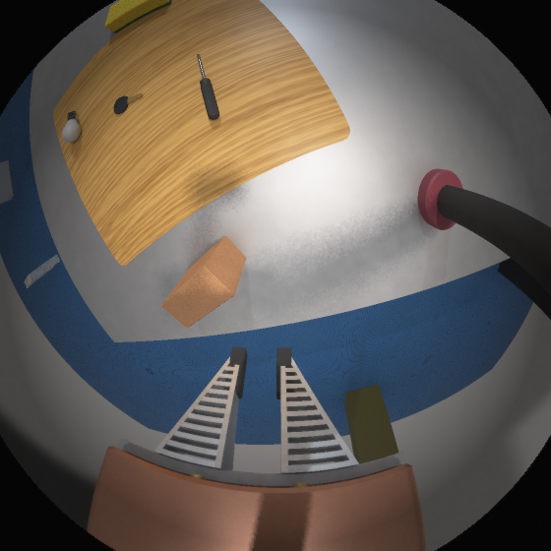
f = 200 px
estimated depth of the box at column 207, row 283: 18 cm.
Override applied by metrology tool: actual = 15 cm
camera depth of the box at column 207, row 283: 15 cm.
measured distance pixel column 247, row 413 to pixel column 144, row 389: 117 cm.
